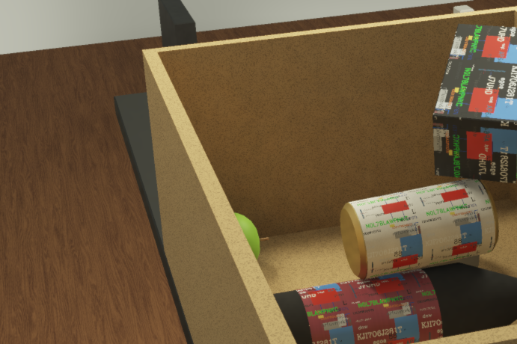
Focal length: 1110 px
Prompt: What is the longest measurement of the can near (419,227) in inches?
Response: 5.2 inches

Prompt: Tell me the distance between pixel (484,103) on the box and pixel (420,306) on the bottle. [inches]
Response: 6.9 inches

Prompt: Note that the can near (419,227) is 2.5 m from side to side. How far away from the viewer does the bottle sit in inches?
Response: 35.9 inches

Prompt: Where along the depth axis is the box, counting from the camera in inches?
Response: 35.8 inches

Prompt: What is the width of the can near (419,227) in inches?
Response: That 2.5 m doesn't fit this picture. I'd estimate 2.5 inches.

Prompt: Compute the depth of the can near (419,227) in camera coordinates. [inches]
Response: 35.8 inches

